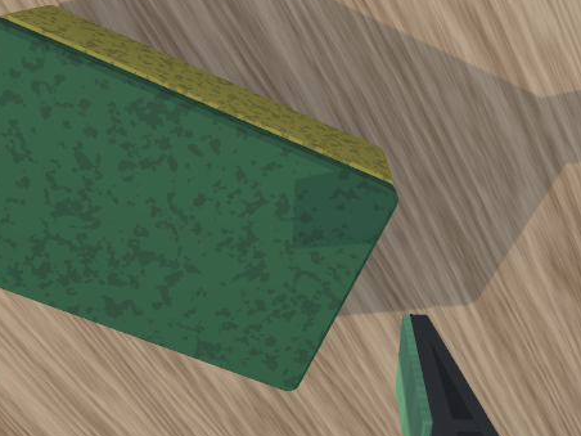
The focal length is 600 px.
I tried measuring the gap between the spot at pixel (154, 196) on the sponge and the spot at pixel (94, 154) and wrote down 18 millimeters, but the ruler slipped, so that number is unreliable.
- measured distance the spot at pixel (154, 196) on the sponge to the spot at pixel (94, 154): 16 millimeters
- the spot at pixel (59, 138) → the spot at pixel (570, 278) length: 144 millimeters
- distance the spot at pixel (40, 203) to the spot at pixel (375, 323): 102 millimeters
